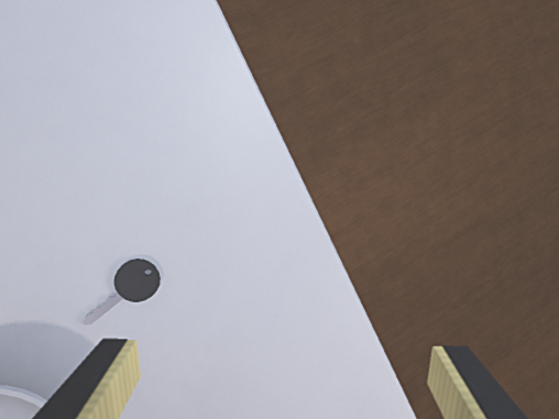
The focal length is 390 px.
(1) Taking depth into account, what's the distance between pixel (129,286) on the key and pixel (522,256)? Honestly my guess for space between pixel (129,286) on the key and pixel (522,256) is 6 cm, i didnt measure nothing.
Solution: Approximately 152 cm
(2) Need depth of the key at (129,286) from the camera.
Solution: Approximately 25 cm
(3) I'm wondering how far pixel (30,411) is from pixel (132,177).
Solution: Approximately 16 cm
